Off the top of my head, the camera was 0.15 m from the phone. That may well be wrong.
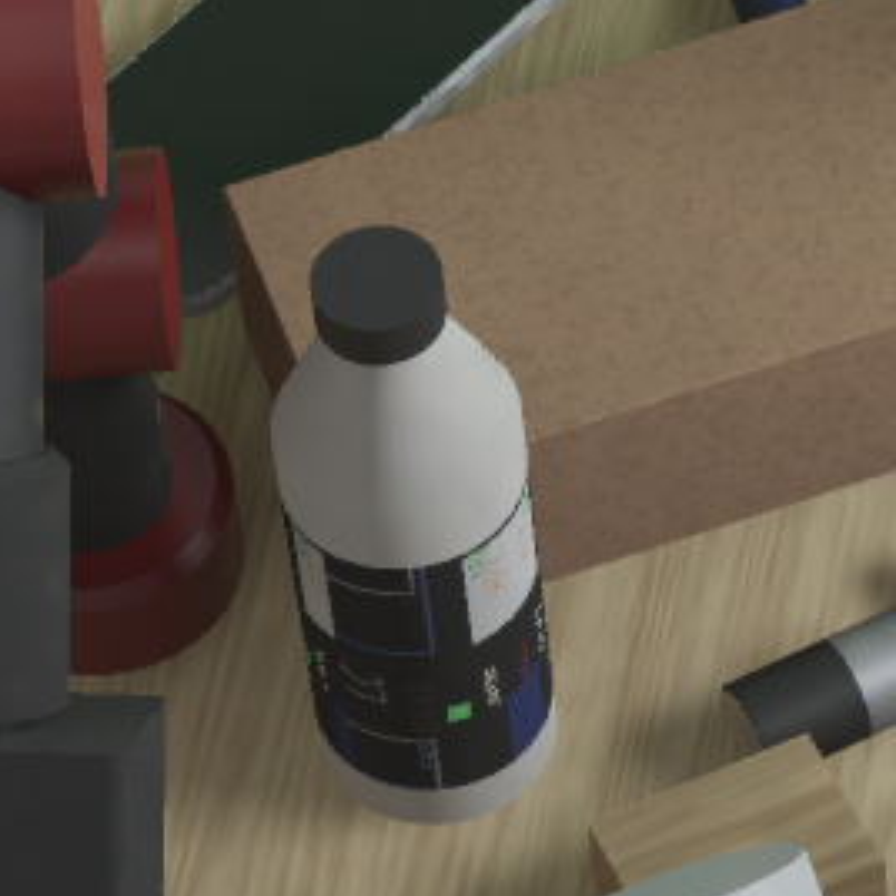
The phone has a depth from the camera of 1.8 m.
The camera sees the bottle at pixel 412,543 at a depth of 1.56 m.
